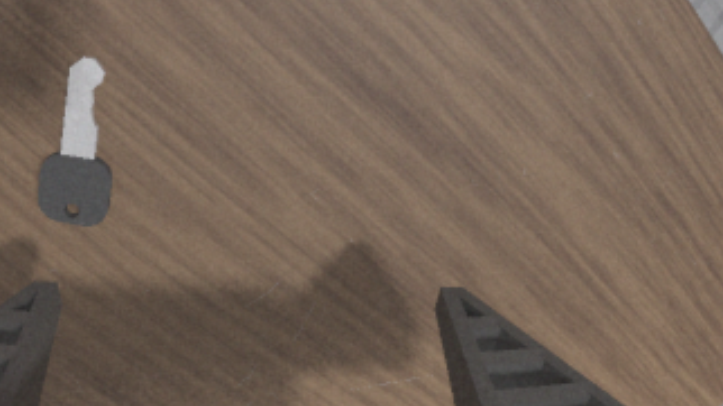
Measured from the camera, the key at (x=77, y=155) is 15.6 cm away.
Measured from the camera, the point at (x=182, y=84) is 15.7 cm away.
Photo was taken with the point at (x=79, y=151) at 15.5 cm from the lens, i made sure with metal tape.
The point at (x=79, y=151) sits 15.5 cm from the camera.
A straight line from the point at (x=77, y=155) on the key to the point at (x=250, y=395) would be 8.8 cm long.
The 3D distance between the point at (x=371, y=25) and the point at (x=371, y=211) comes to 4.9 cm.
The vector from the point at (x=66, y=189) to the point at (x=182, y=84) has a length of 4 cm.
